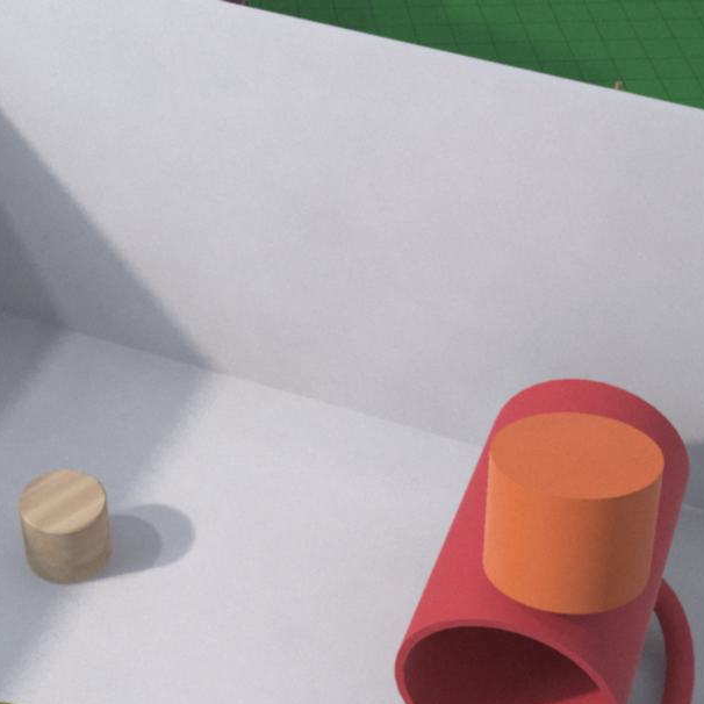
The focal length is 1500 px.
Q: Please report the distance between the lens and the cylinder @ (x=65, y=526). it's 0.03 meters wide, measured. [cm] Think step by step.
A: True span ≈ 3.0 cm, as given
Edges: (22, 531), (108, 522)
Apparent span = sqrt((108 - 22)^2 + (531 - 522)^2) = 86 px
Depth = focal length * true span / apparent span = 1500 * 3.0 / 86 = 52.3 cm
